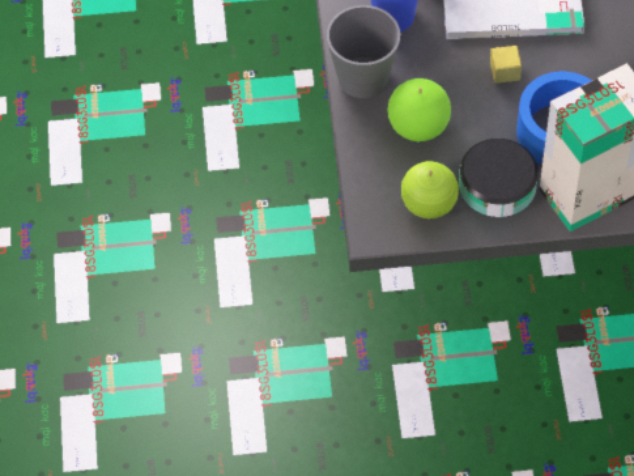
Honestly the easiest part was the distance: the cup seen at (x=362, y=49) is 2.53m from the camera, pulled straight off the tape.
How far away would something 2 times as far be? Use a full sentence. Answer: Going by the figure you gave, it's 5.06m.
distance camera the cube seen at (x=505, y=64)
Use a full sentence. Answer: Seen from the camera, the cube seen at (x=505, y=64) lies at a depth of 2.5m.
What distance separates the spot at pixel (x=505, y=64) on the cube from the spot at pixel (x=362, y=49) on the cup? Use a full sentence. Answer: As the crow flies, the spot at pixel (x=505, y=64) on the cube to the spot at pixel (x=362, y=49) on the cup is 0.16m.
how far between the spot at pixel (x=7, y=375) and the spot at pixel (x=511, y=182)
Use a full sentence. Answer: The Euclidean distance from the spot at pixel (x=7, y=375) to the spot at pixel (x=511, y=182) measures 1.05m.
